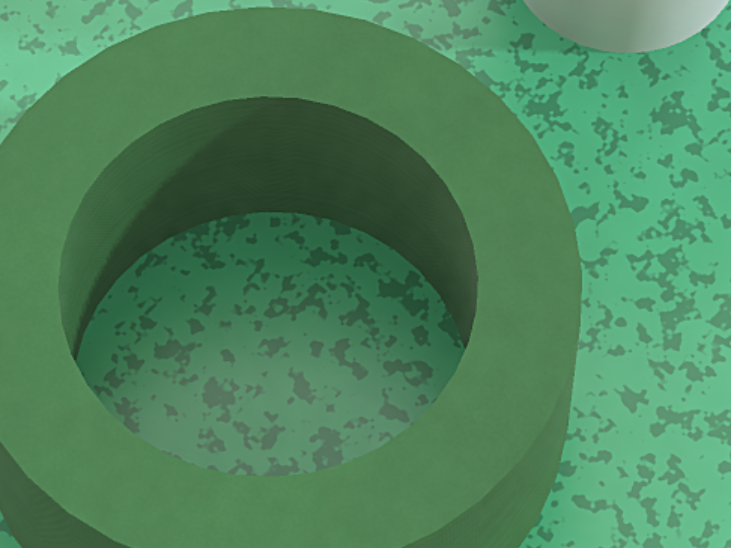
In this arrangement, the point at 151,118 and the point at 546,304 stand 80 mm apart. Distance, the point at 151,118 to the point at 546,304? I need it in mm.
80 mm.
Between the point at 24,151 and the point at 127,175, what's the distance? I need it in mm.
Approx. 21 mm.
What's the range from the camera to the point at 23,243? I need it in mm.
Approx. 784 mm.
